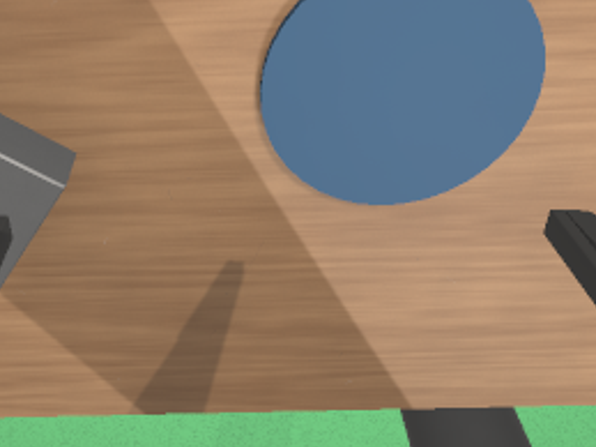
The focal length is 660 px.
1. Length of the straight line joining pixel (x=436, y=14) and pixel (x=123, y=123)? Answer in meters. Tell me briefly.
About 0.108 metres, straight-line.
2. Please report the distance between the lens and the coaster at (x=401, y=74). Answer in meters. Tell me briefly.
Depth: 0.216 metres.
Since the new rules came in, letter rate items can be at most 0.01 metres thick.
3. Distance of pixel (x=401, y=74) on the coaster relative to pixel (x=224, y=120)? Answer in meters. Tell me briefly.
Close to 0.06 metres.
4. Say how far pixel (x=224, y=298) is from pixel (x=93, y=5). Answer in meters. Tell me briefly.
roughly 0.132 metres
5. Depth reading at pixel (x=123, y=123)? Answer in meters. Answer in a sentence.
It's roughly 0.22 metres from the lens.
